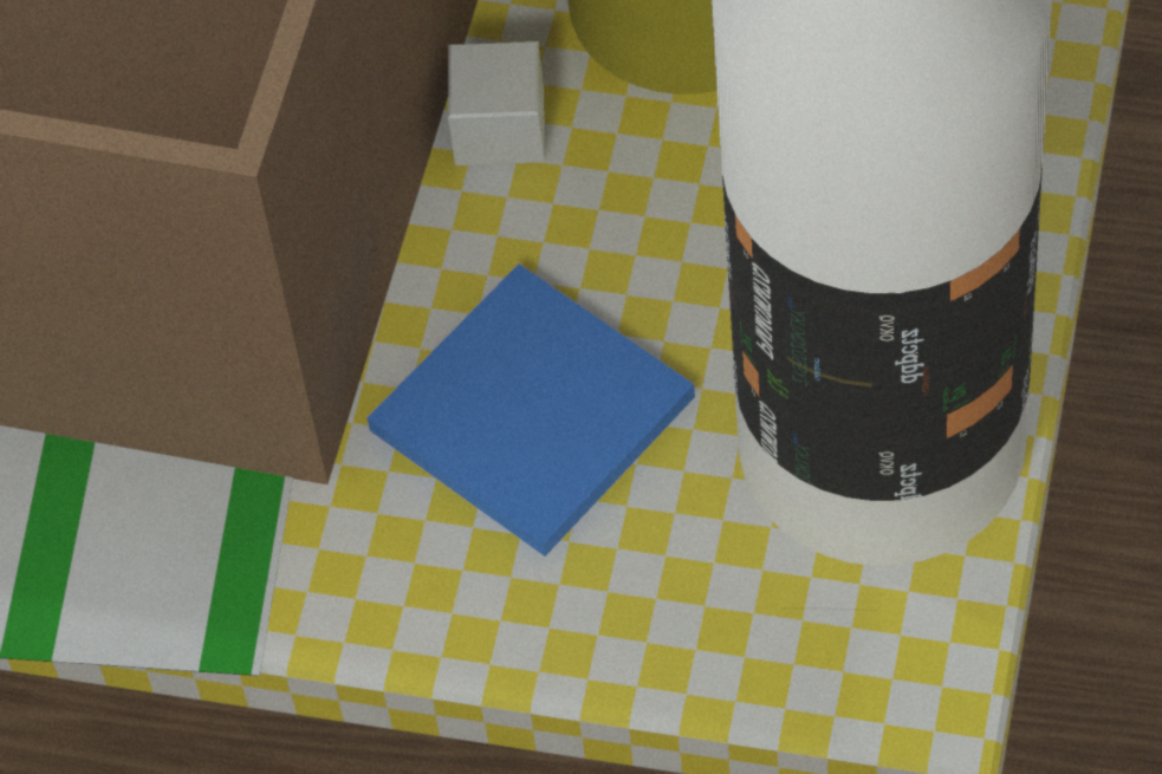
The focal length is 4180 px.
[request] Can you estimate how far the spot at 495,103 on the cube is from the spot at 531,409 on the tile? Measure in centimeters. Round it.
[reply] Approx. 10 cm
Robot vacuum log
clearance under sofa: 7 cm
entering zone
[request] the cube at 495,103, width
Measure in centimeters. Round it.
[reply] Approx. 3 cm
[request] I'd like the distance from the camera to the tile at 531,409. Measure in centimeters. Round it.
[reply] Approx. 128 cm
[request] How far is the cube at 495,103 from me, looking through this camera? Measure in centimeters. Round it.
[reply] Approx. 131 cm
